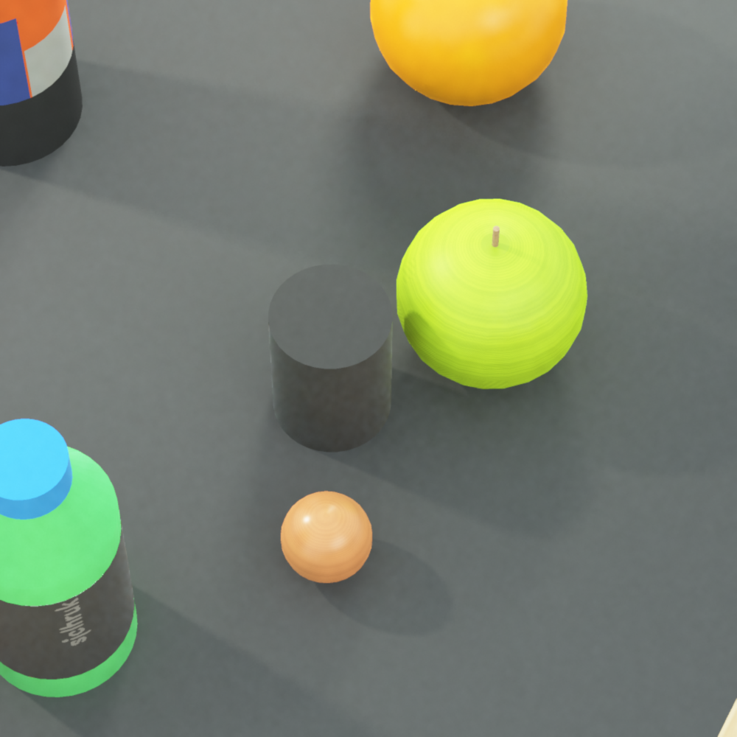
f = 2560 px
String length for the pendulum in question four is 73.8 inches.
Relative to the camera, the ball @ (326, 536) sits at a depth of 35.8 inches.
